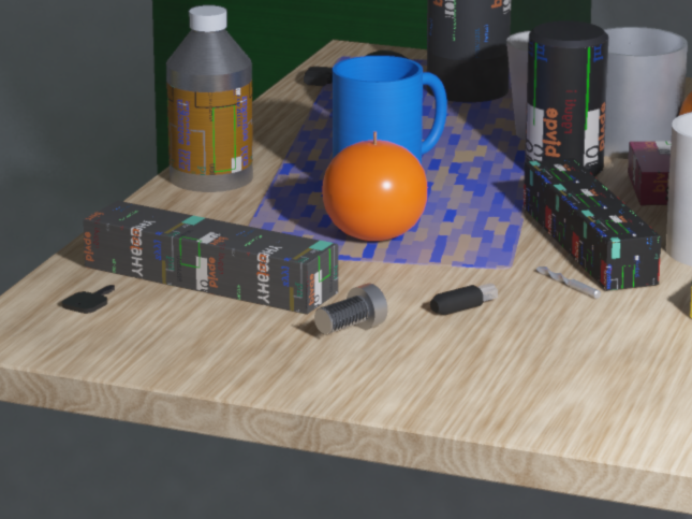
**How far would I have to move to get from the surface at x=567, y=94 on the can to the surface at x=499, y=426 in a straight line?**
It comes to 47 centimeters.

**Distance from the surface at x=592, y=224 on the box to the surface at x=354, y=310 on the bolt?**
Just about 21 centimeters.

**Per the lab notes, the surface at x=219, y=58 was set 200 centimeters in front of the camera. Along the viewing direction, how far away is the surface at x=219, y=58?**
Depth: 200 centimeters.

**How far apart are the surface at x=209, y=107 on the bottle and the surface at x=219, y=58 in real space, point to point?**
4 centimeters

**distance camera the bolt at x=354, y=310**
175 centimeters from the camera.

